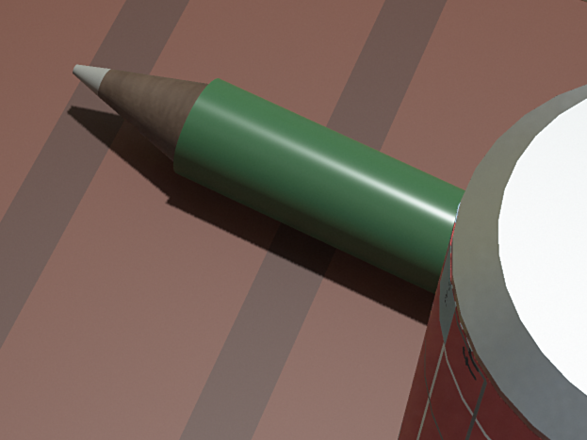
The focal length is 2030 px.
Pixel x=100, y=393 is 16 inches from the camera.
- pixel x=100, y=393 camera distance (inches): 16
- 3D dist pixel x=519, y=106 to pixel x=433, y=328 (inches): 8
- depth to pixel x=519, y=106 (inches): 18
